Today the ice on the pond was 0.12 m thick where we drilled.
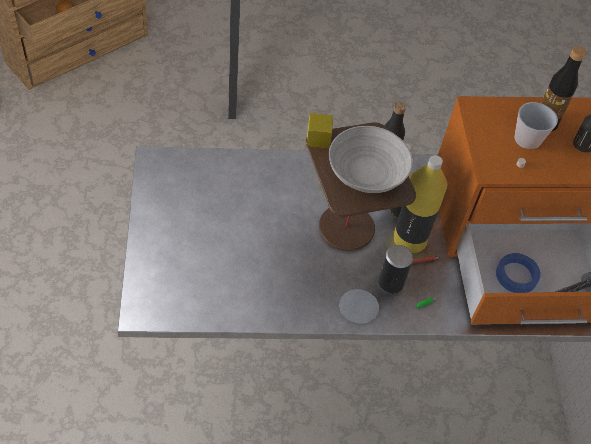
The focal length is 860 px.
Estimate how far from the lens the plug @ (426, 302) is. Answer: 2.08 m.
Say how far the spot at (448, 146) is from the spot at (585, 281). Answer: 0.48 m.
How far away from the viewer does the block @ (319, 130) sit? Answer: 1.99 m.
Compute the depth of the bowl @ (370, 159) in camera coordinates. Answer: 2.02 m.
